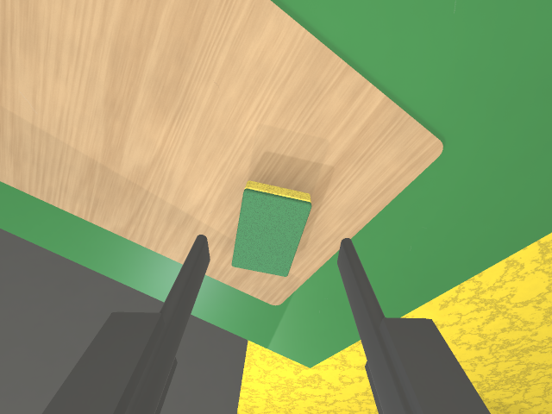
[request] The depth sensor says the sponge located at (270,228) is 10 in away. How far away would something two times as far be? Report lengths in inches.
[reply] 20
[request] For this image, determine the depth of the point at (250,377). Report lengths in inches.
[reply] 83.9
